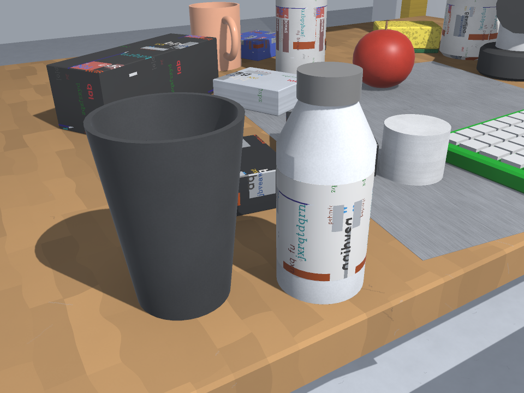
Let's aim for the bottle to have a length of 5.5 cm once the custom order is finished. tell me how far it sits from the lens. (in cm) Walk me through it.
Actual span: about 12.1 cm
Endpoints: (326, 61), (326, 303)
Span in the image = 303 - 61 = 242 px
Focal length: about 500 px
Distance = focal length * actual span / span in the image = 500 * 12.1 / 242 = 25.0 cm
